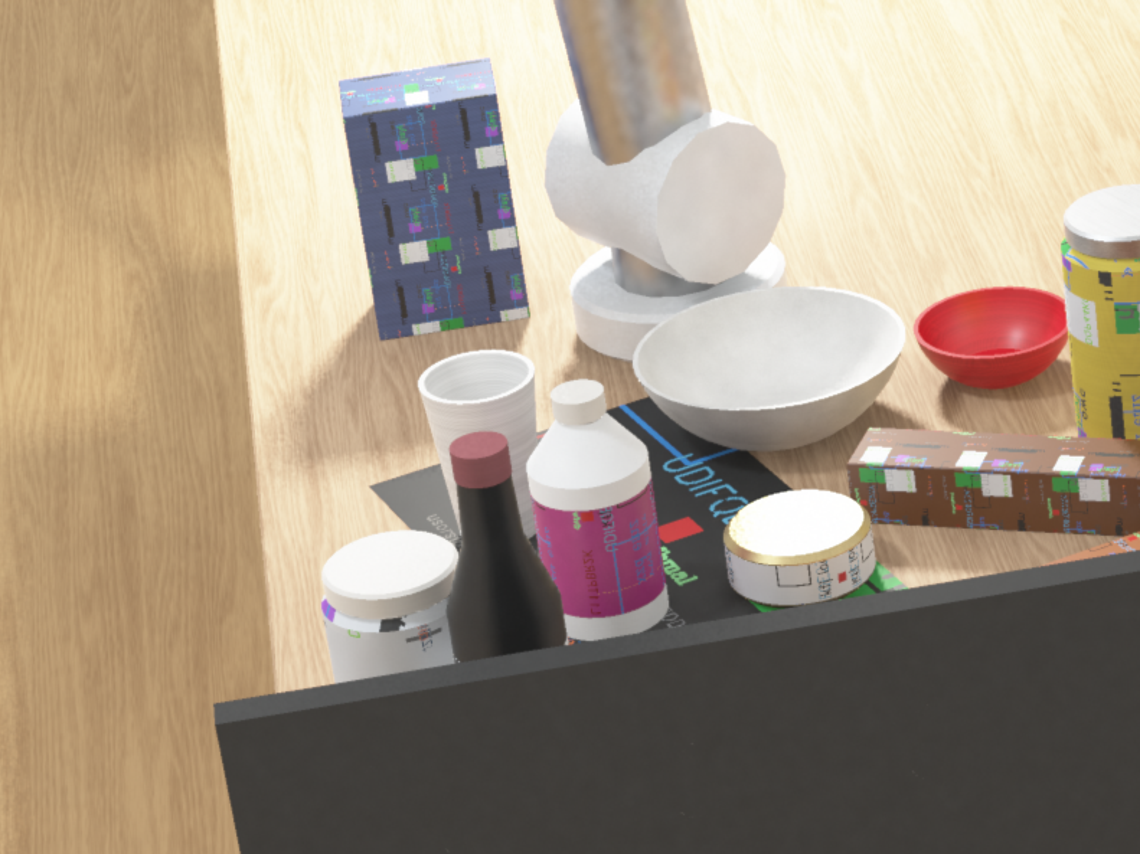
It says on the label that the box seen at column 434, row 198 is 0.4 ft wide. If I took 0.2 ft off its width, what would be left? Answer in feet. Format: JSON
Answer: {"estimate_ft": 0.2}
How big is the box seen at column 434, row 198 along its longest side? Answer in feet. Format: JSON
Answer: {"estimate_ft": 0.7}
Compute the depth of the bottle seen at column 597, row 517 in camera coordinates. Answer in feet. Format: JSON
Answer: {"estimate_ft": 10.5}
